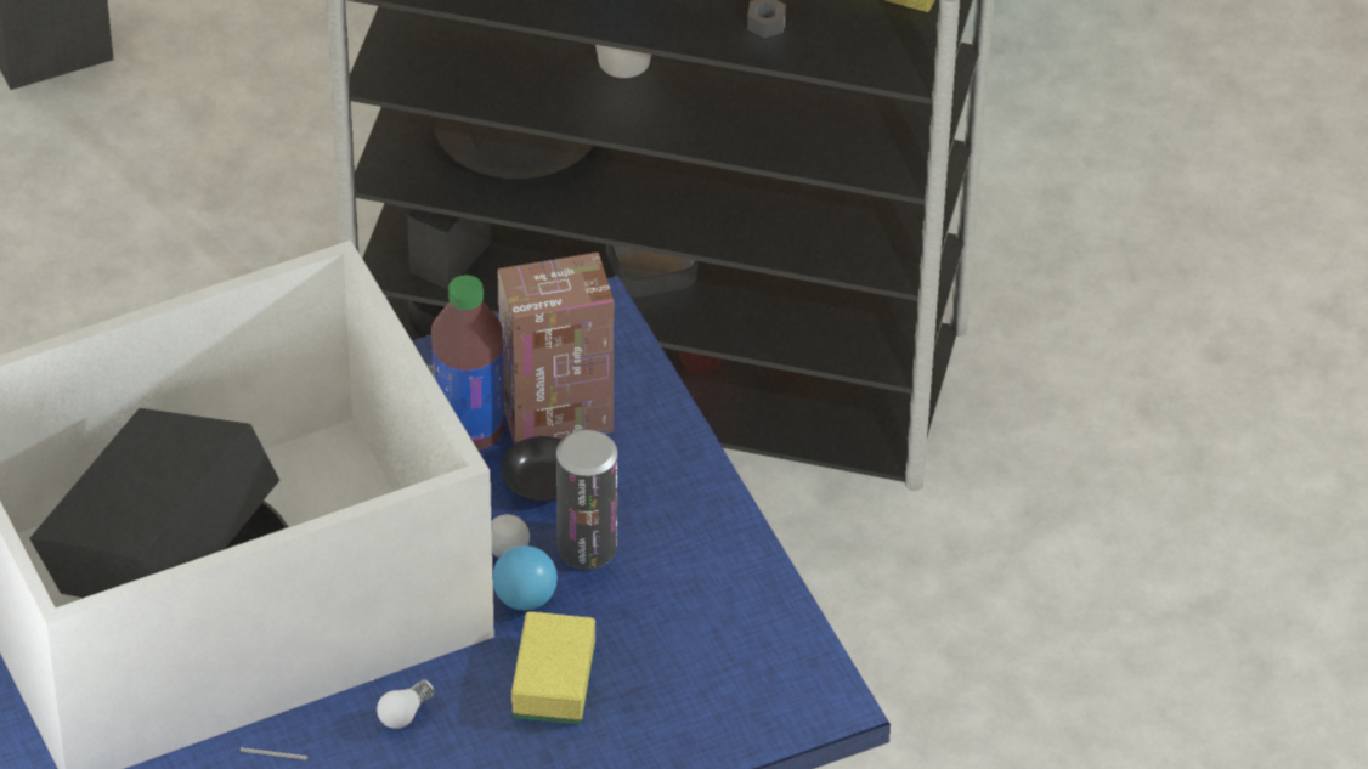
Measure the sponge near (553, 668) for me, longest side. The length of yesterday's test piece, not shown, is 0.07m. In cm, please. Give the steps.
Distance ~ 430.3 cm
Edge pixels: (544, 721), (562, 614)
Size in the image = sqrt((562 - 544)**2 + (721 - 614)**2) = 109 px
Focal length ~ 4960 px
True size = distance * size in the image / focal length = 430.3 * 109 / 4960 = 9.5 cm
